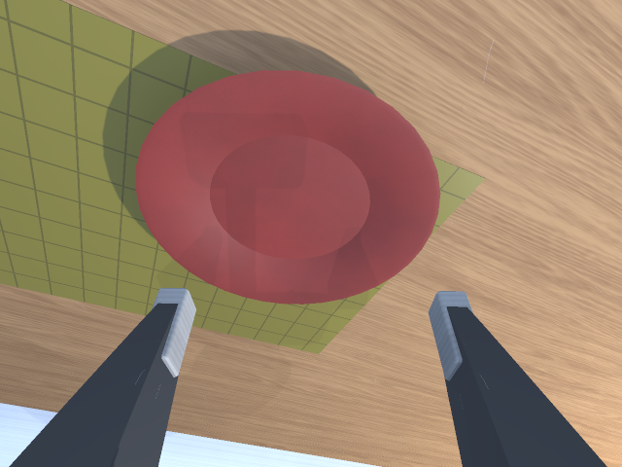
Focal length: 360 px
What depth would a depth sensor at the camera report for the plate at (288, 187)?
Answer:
0.211 meters
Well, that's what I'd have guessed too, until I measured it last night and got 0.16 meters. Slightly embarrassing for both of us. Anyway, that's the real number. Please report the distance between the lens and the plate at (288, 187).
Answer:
0.16 meters
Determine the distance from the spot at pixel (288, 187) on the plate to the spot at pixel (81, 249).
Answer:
0.126 meters
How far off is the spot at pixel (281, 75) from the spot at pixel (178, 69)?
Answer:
0.04 meters
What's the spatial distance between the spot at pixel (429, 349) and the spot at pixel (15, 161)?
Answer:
0.274 meters
